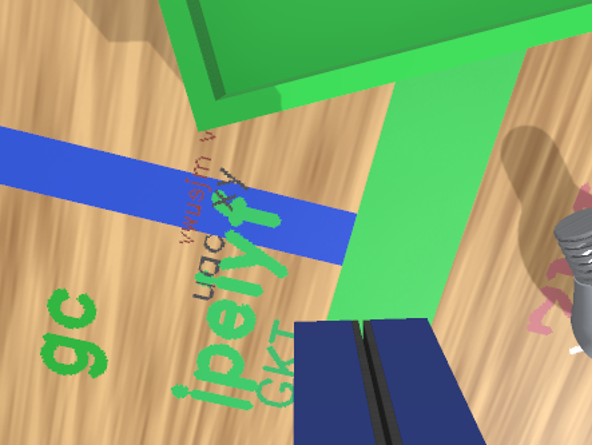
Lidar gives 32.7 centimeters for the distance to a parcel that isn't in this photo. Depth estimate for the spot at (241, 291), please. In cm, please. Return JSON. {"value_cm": 16.1}
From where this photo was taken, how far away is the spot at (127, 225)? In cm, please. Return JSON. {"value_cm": 15.6}
